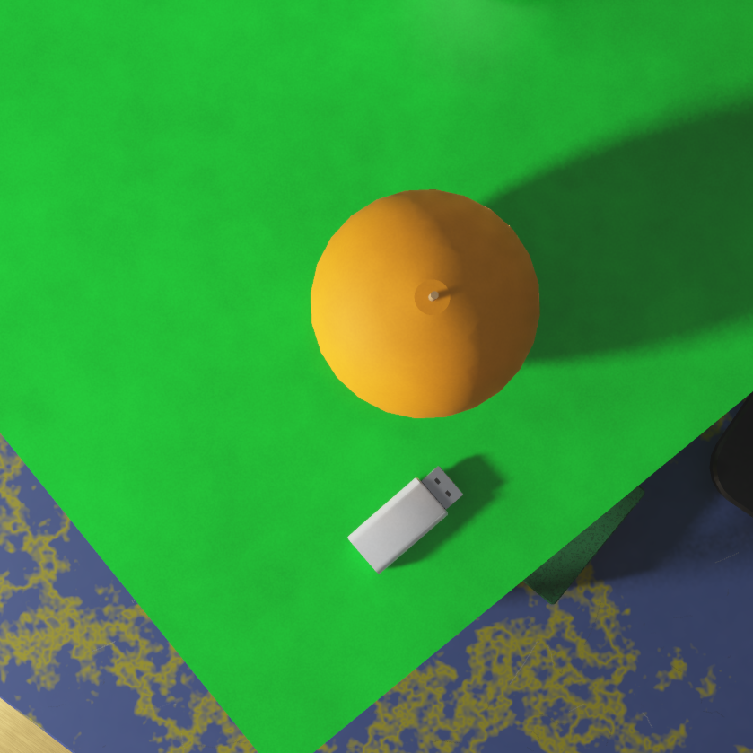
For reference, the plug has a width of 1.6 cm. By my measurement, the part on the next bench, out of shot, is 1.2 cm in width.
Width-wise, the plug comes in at 1.6 cm.
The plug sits 38.9 cm from the camera.
